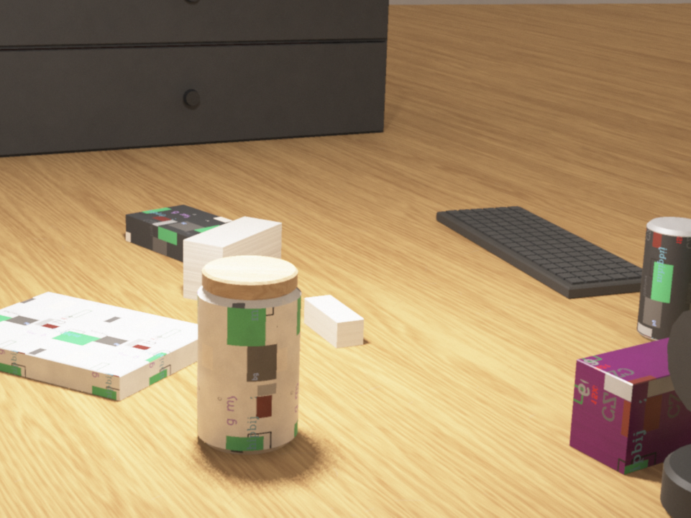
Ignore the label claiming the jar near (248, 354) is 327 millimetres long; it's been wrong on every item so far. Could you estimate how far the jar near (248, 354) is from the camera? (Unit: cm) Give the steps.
Physical span ≈ 15.8 cm
Edges: (246, 454), (250, 256)
Apparent span = √((250 - 246)² + (454 - 256)²) = 198 px
Focal length ≈ 1310 px
Distance = focal length · physical span / apparent span = 1310 · 15.8 / 198 = 104.5 cm
